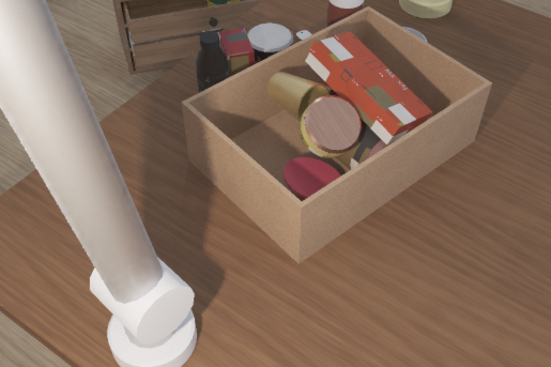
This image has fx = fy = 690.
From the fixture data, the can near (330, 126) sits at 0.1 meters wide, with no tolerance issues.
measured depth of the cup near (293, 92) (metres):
1.1
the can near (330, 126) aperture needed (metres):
0.1
